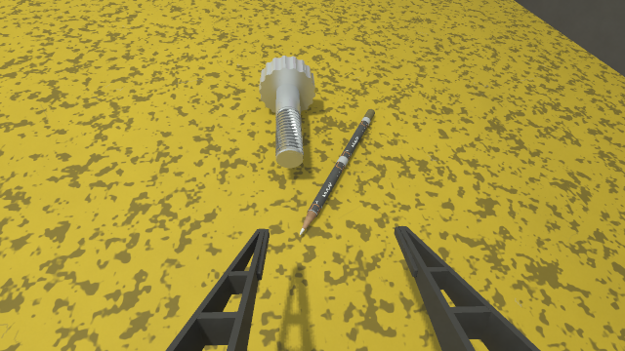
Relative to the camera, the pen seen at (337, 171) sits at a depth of 22 cm.
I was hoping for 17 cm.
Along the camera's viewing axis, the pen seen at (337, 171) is 22 cm out.
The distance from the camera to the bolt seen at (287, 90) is 23 cm.
